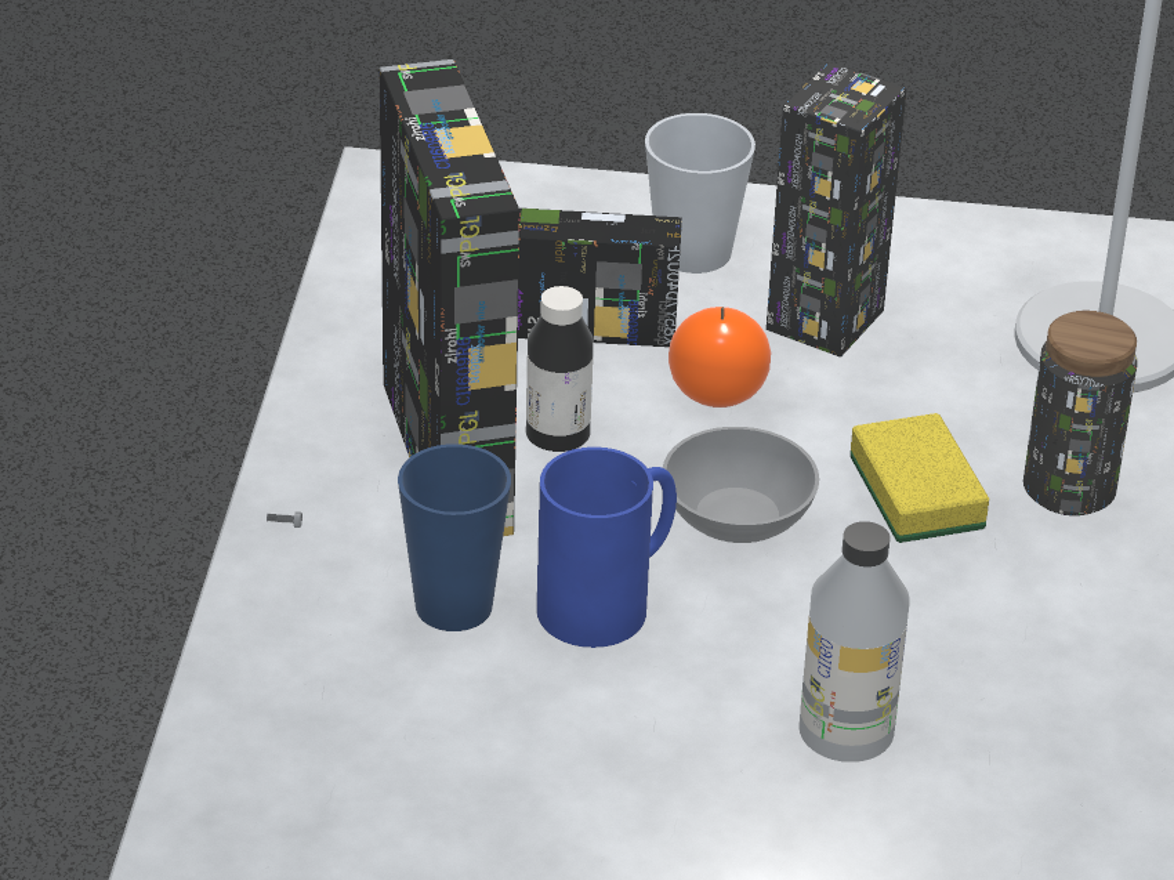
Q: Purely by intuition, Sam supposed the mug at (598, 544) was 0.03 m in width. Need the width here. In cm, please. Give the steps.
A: Distance from the camera ≈ 224.3 cm
Edges: (539, 545), (658, 548)
Size in the image = √((658 − 539)² + (548 − 545)²) = 119 px
Focal length ≈ 3300 px
Actual size = distance from the camera × size in the image ÷ focal length = 224.3 × 119 ÷ 3300 = 8.1 cm
